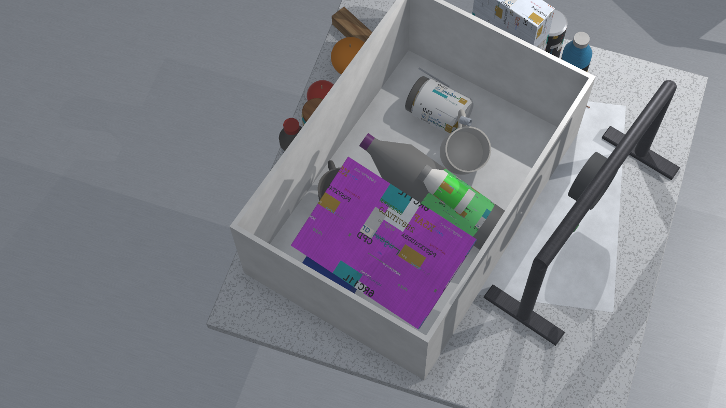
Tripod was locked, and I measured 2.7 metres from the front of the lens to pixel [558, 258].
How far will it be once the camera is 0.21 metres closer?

That comes to 2.49 metres.

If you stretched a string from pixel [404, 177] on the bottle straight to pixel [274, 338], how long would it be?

Measured in 3D, the distance from pixel [404, 177] on the bottle to pixel [274, 338] is 0.48 metres.

